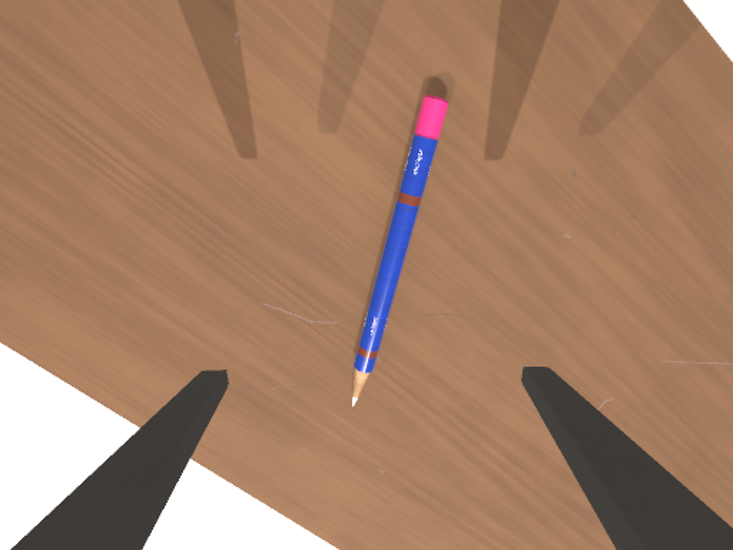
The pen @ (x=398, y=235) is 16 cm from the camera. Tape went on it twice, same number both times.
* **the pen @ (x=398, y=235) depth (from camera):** 16 cm
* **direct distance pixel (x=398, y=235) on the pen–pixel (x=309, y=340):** 6.7 cm
